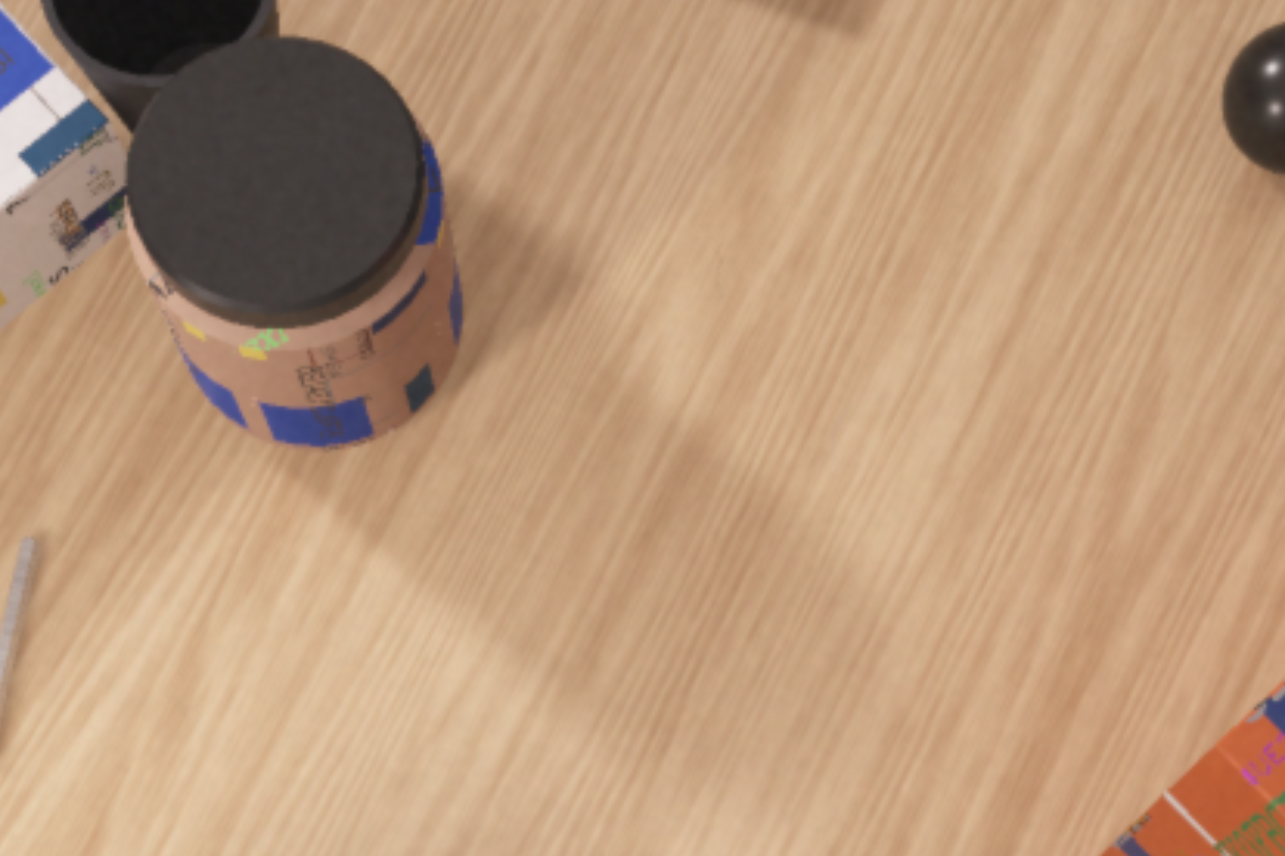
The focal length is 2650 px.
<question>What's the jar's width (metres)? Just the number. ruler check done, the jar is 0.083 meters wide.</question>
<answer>0.083</answer>
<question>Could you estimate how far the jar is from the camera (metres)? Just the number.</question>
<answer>0.691</answer>
